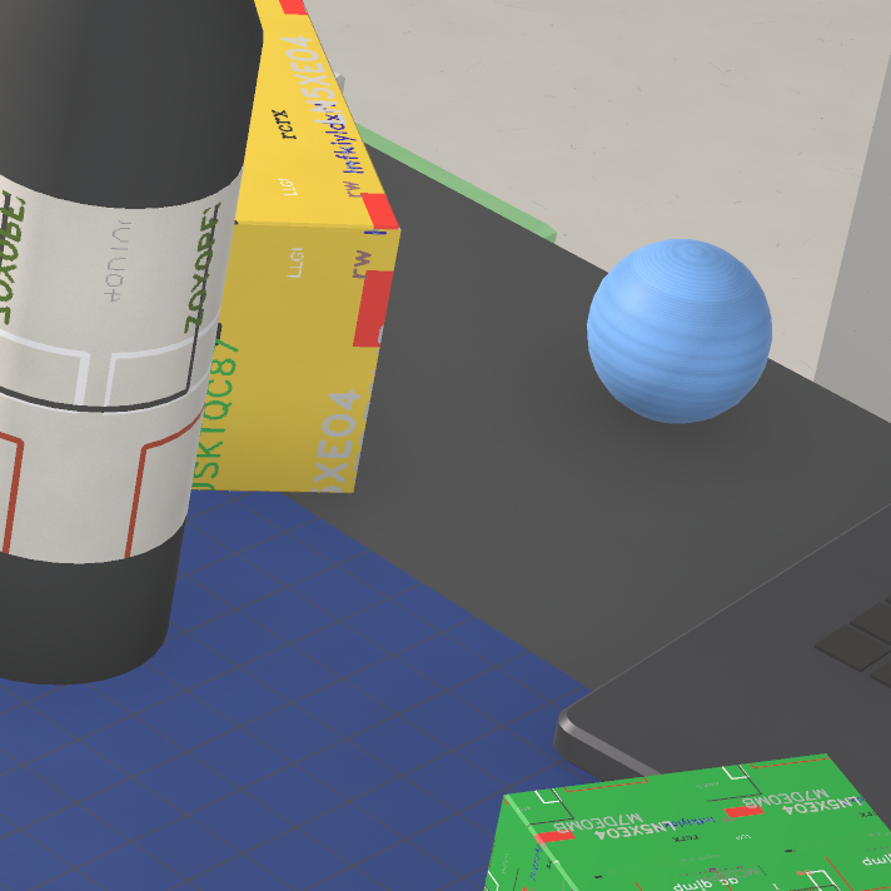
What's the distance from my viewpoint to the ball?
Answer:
1.51 metres
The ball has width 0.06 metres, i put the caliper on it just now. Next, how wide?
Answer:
0.06 metres
